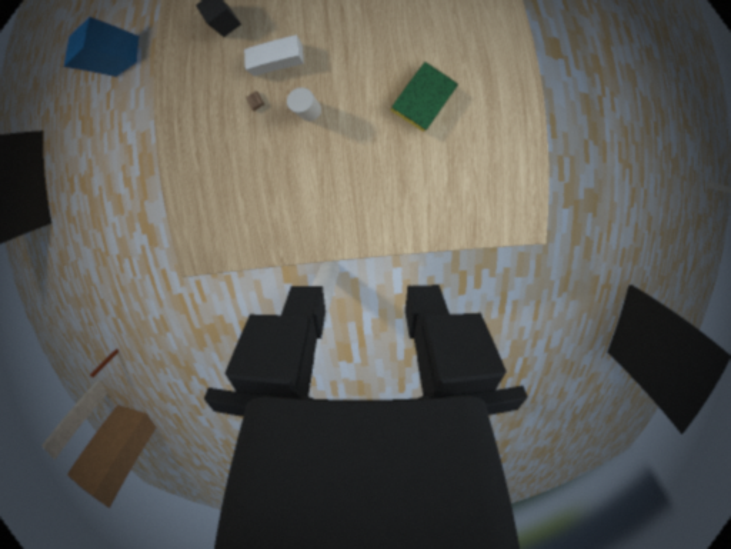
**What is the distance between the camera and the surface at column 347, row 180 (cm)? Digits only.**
41.6

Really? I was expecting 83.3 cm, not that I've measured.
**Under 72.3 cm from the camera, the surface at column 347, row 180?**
Yes

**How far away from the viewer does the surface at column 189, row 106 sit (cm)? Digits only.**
35.6

